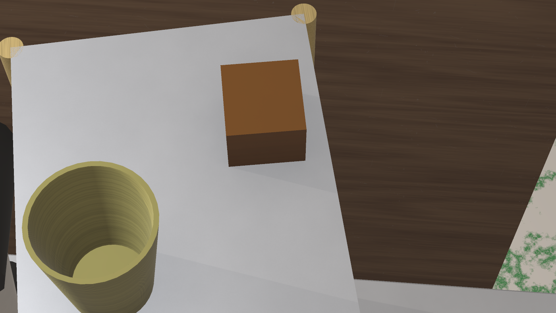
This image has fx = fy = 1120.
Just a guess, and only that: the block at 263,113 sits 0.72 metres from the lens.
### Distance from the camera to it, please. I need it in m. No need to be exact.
~0.68 metres

